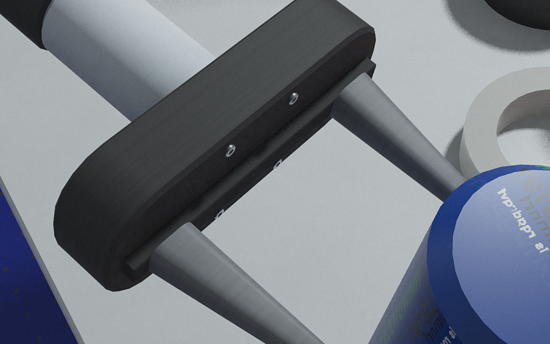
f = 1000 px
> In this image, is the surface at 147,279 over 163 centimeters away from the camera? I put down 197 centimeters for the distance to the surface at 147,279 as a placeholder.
No
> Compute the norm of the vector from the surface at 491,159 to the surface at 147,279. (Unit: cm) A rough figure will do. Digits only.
21
